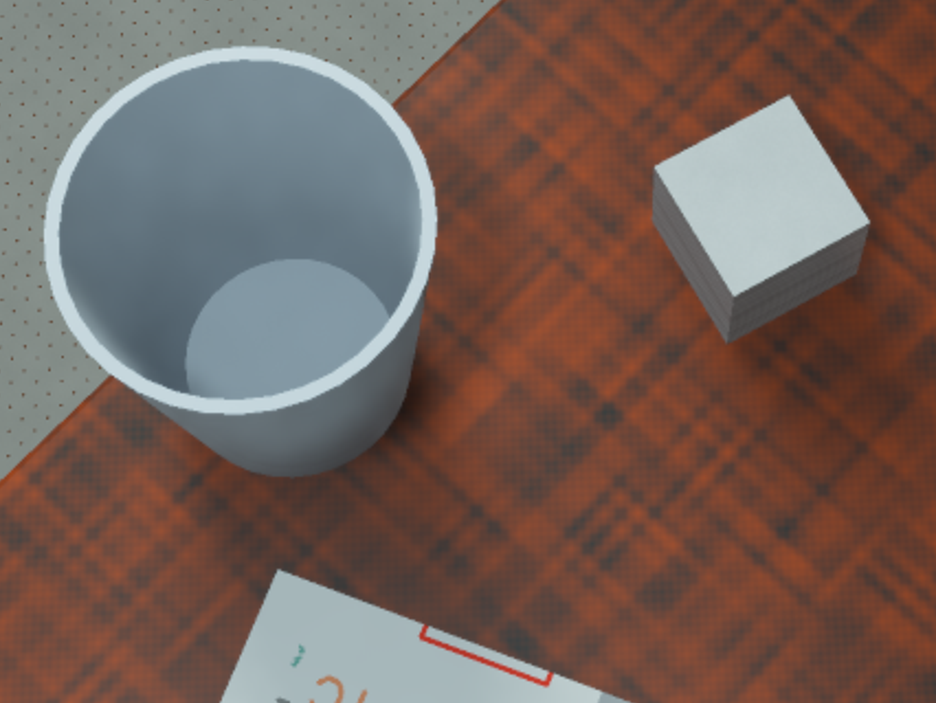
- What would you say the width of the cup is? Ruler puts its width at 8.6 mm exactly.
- 8.6 mm can't be right. It looks like about 8.6 cm.
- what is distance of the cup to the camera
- Maybe 63.8 cm.
